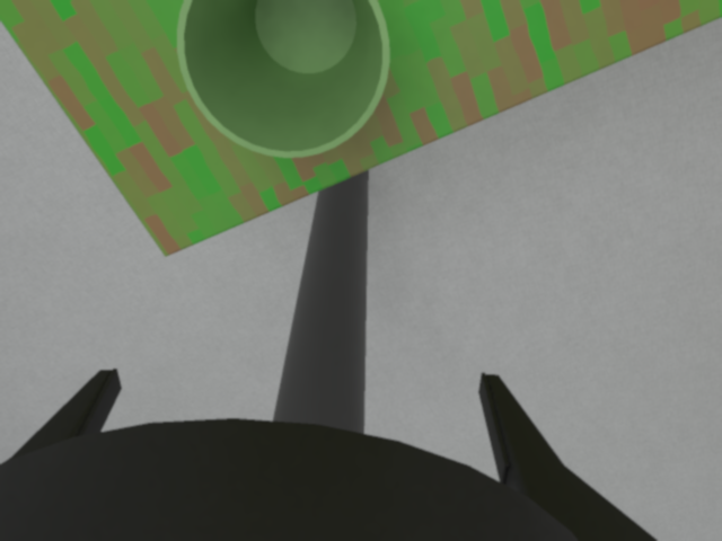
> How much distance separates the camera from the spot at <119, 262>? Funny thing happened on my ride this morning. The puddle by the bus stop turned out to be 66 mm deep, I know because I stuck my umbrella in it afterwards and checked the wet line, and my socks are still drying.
1315 mm
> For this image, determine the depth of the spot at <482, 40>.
356 mm
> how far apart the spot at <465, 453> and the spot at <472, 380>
239 mm
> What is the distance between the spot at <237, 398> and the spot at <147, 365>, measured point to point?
225 mm
